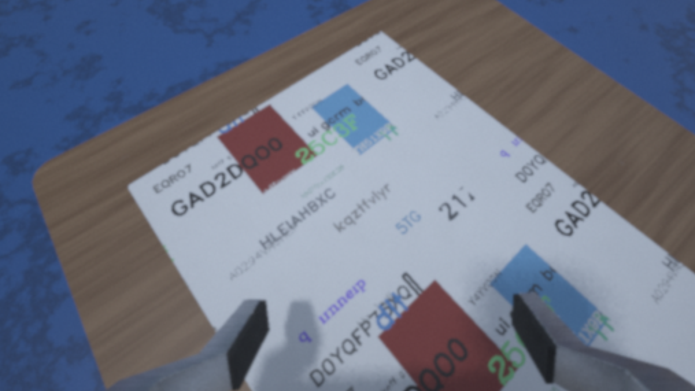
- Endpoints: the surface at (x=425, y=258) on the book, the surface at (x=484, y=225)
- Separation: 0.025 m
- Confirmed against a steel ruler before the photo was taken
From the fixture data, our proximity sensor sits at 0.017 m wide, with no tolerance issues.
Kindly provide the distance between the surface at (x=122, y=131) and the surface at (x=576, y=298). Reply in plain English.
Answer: Straight-line distance, the surface at (x=122, y=131) to the surface at (x=576, y=298): 0.212 m.
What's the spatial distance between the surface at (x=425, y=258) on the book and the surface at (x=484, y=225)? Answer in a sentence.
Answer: Between the surface at (x=425, y=258) on the book and the surface at (x=484, y=225), the distance is 0.025 m.
